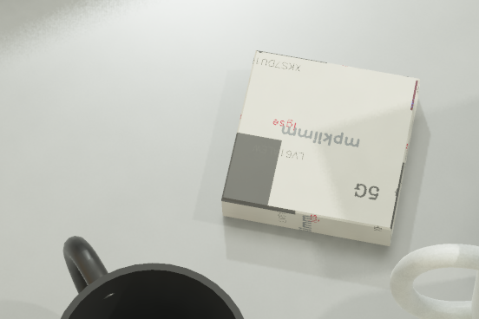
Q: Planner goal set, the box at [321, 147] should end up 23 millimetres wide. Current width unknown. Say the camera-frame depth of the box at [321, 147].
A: 1028 millimetres
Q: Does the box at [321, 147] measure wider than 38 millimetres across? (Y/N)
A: Y
